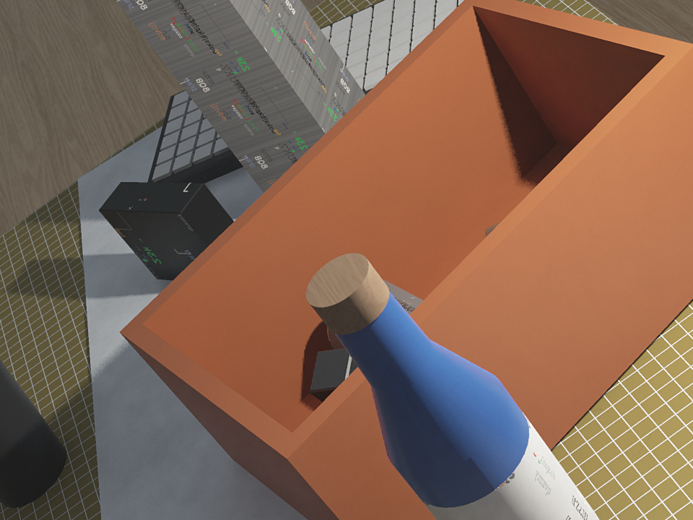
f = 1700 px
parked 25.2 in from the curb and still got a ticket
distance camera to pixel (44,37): 136.2 in.
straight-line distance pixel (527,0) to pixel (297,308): 14 in.
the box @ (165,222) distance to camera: 45.7 in.
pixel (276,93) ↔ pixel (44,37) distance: 95.4 in.
